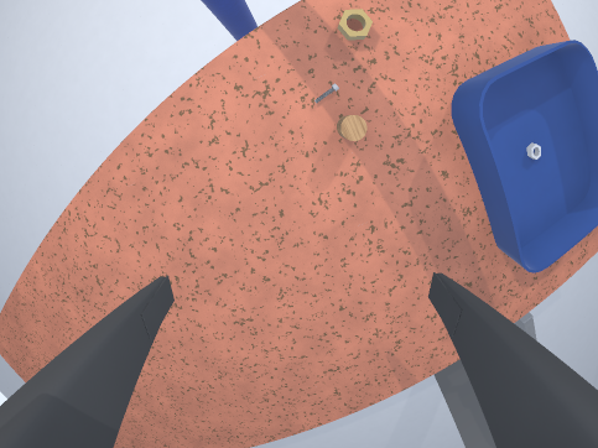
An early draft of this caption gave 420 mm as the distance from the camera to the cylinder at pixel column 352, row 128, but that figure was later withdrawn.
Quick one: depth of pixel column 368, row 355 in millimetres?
433
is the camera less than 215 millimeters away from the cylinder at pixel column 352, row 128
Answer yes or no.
no
